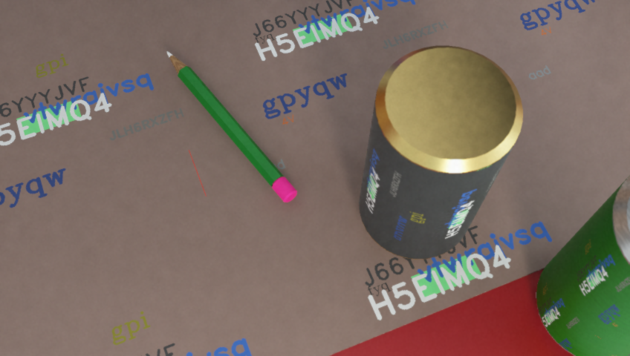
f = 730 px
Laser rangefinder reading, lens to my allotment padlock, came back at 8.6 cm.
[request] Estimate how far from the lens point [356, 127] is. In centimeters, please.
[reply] Roughly 45.8 cm
